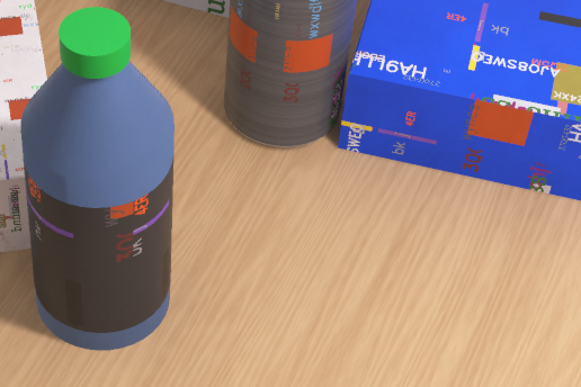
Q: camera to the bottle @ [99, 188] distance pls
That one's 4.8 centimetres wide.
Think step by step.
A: Physical span = 4.8 cm (from the question)
Edge pixels: (25, 178), (172, 178)
Span in the image = 172 - 25 = 147 px
Focal length ≈ 1490 px
Depth = focal length · physical span / span in the image = 1490 · 4.8 / 147 = 48.7 cm
